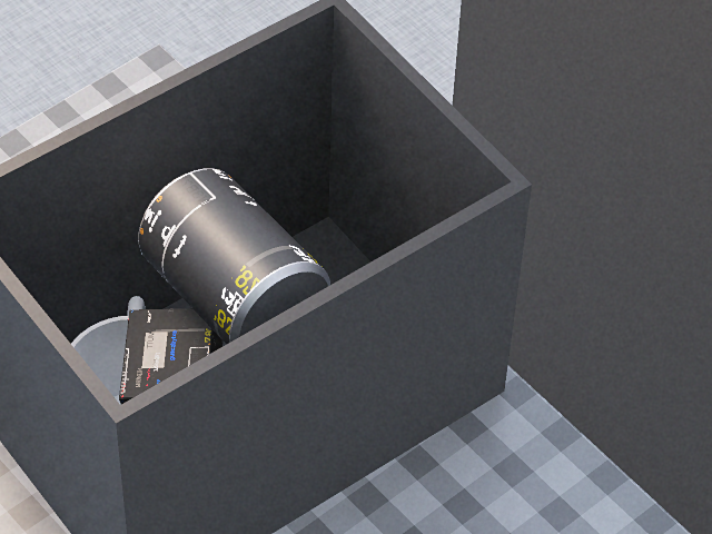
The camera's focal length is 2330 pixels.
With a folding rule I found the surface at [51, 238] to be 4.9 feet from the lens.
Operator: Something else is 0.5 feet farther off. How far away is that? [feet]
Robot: 5.4 feet
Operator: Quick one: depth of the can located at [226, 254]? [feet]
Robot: 4.6 feet
